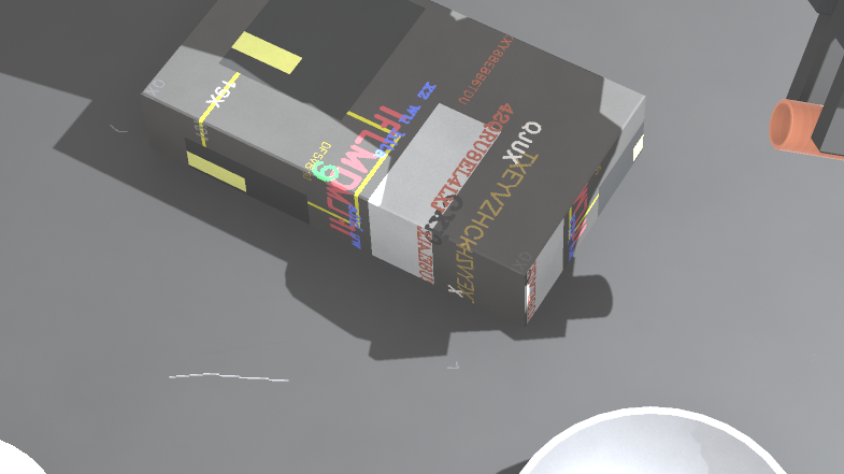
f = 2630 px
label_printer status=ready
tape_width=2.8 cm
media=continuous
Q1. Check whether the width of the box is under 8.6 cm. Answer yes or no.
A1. no

